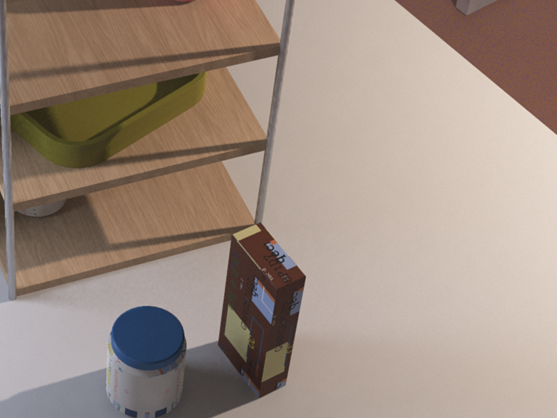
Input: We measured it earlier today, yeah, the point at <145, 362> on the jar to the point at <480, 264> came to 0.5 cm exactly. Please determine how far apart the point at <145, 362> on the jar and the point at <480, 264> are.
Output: I think there's been a mix-up: it looks like 0.5 m, not 0.5 cm.
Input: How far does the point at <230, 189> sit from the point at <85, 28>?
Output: about 0.36 m
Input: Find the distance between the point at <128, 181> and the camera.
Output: about 1.71 m
